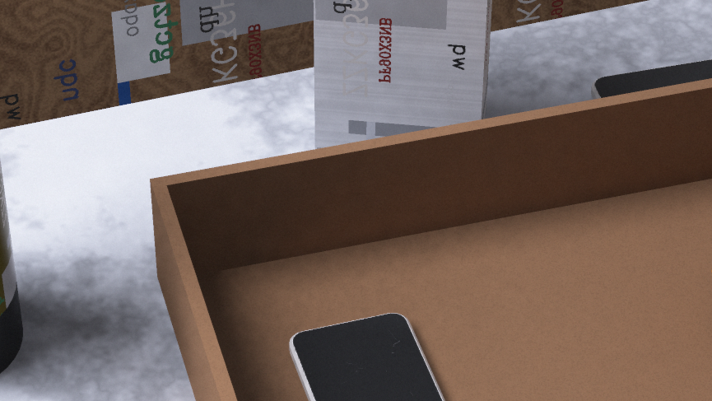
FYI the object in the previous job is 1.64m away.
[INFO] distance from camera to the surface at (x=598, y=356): 1.26m
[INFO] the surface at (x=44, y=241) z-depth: 1.33m
